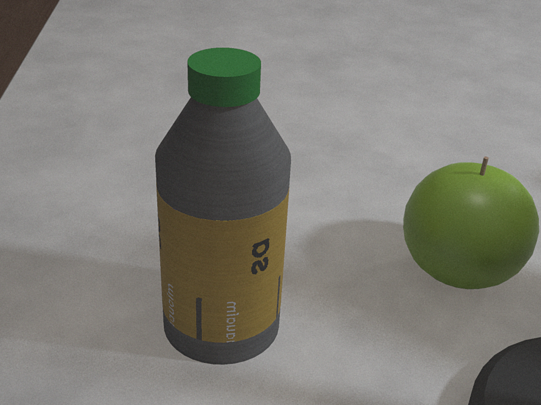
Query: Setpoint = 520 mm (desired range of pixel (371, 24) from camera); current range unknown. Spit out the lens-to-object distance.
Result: around 749 mm
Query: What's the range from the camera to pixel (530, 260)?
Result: around 427 mm
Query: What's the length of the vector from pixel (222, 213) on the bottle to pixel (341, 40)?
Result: around 451 mm
